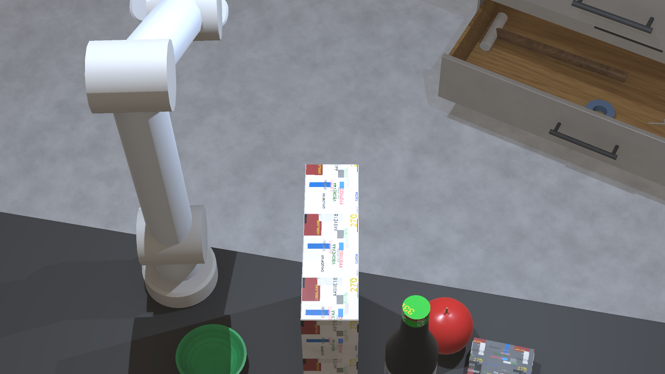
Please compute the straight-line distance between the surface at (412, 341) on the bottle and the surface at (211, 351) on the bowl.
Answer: 0.31 m.
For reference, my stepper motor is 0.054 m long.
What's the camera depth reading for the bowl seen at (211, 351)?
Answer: 1.46 m.
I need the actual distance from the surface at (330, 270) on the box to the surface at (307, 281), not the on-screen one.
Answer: 0.03 m.
